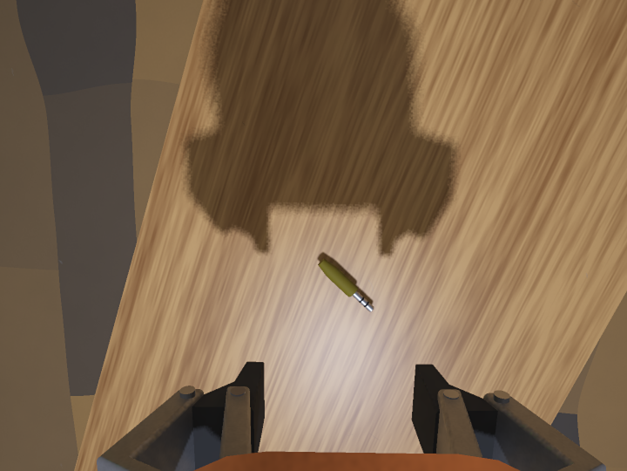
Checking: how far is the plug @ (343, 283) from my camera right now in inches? ~8.4 inches.
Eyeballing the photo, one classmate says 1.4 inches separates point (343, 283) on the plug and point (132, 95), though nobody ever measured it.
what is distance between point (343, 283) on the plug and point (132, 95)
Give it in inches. ~5.3 inches.
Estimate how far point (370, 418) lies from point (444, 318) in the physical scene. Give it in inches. ~2.8 inches.
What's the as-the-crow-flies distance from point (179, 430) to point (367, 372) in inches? ~5.2 inches.
